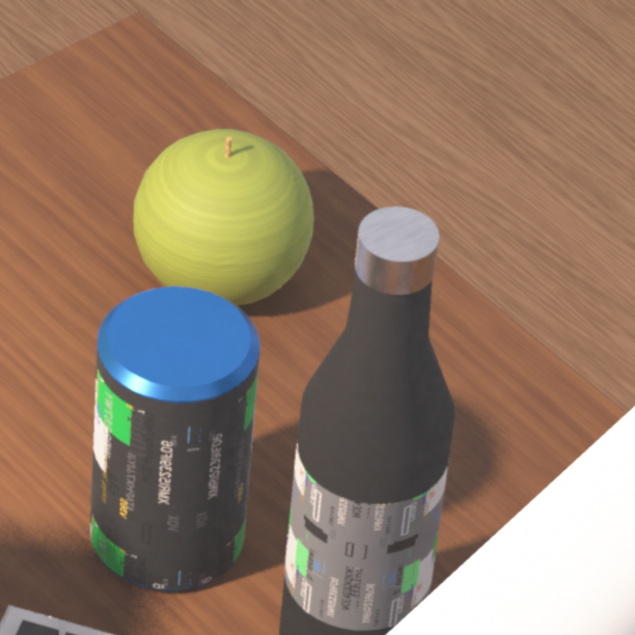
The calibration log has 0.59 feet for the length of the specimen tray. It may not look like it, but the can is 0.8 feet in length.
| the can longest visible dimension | 0.8 feet. |
